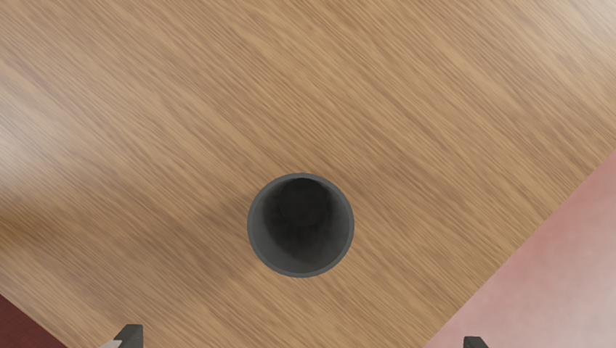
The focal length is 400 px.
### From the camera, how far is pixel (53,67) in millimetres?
318 millimeters

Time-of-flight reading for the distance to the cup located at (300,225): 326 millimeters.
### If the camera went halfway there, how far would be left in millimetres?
163 millimeters

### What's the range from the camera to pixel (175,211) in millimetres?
330 millimeters

